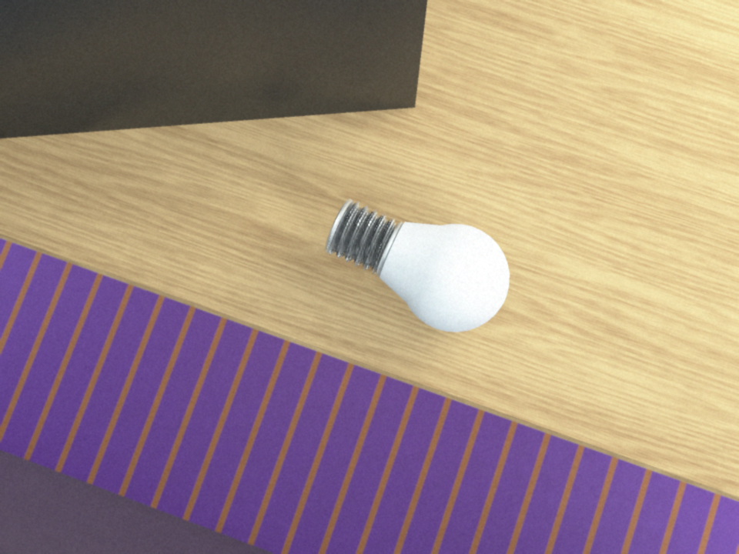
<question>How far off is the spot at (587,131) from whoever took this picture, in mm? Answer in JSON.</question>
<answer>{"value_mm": 316}</answer>
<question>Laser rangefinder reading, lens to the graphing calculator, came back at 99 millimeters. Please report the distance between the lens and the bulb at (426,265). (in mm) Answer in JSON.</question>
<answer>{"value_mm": 268}</answer>
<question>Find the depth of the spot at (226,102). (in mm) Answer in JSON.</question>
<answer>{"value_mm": 297}</answer>
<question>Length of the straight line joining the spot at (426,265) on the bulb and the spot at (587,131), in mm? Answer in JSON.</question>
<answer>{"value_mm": 112}</answer>
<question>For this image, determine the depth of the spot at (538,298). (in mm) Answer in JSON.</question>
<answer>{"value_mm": 307}</answer>
